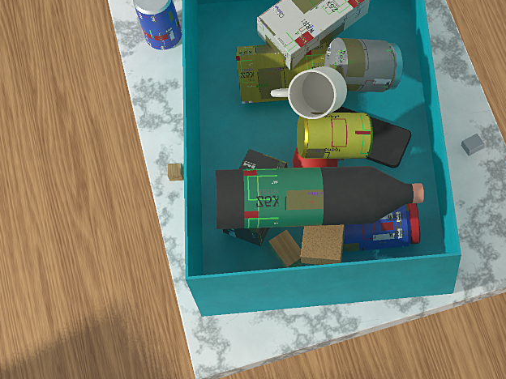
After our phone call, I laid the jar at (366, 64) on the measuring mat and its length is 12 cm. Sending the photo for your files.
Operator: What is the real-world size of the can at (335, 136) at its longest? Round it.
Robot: About 11 cm.
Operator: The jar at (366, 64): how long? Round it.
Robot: 12 cm.
